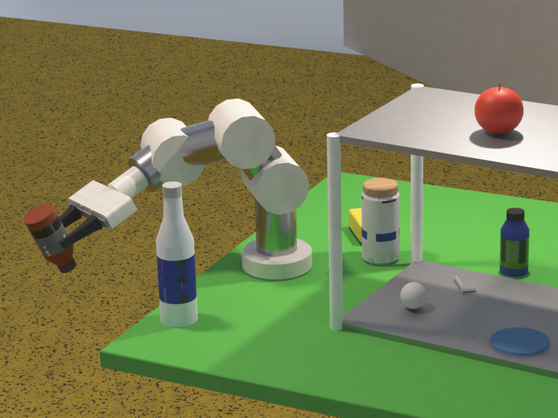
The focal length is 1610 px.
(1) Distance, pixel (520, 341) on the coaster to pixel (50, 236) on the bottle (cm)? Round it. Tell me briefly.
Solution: The distance from pixel (520, 341) on the coaster to pixel (50, 236) on the bottle is 77 cm.
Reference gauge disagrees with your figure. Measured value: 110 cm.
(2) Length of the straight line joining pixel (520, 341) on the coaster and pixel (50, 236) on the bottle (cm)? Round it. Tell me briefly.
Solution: From pixel (520, 341) on the coaster to pixel (50, 236) on the bottle it is 110 cm.
